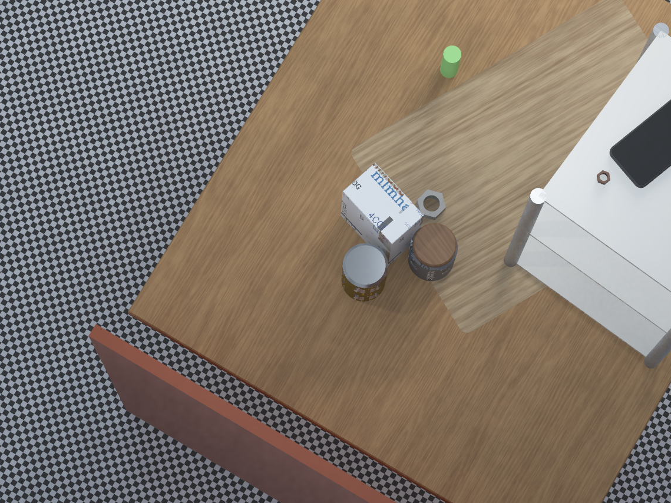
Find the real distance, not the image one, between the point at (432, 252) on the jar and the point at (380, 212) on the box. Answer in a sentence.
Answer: My estimate is 0.11 metres.
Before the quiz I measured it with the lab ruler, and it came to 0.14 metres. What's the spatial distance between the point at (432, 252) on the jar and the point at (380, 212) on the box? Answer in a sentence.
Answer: It comes to 0.14 metres.
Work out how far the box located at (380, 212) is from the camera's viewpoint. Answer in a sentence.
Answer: The camera is 4.85 metres from the box located at (380, 212).
